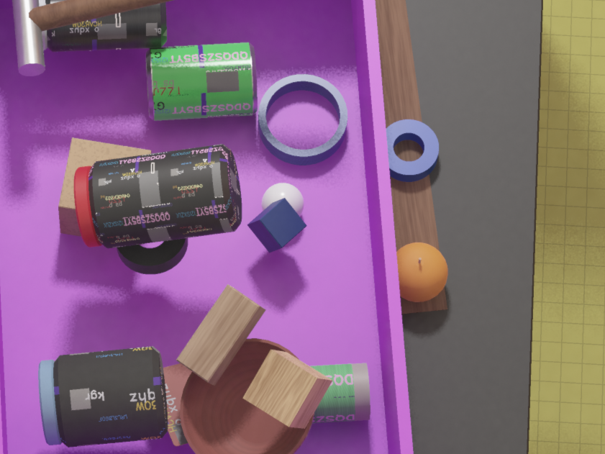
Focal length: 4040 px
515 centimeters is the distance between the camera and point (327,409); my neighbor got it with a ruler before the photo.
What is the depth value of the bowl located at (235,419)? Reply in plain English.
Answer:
The depth at the bowl located at (235,419) is 513 centimeters.
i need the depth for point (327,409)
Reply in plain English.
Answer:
The camera is separated from point (327,409) by 515 centimeters.
